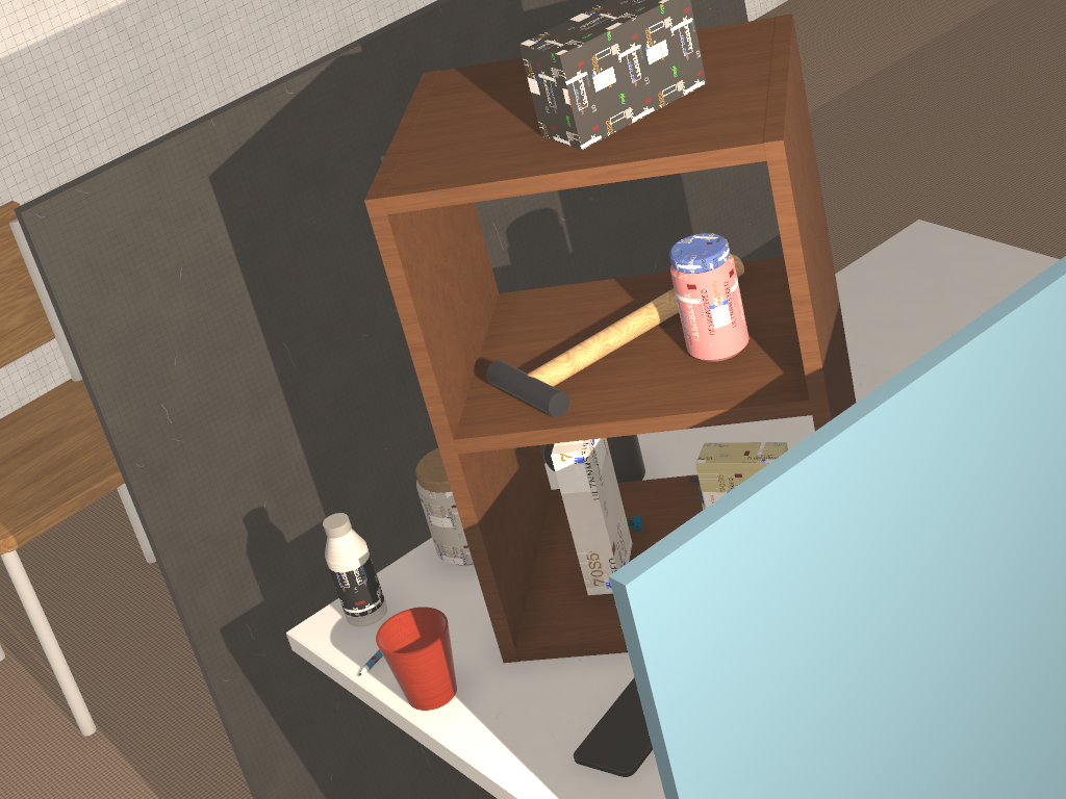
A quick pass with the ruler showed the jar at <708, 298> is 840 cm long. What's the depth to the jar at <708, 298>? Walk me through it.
840 cm can't be right, so I'll go by the picture.
Real span ≈ 12.9 cm
Edge pixels: (696, 235), (721, 360)
Span in the image = √((721 - 696)² + (360 - 235)²) = 127 px
Focal length ≈ 1930 px
Depth = focal length · real span / span in the image = 1930 · 12.9 / 127 = 196.0 cm
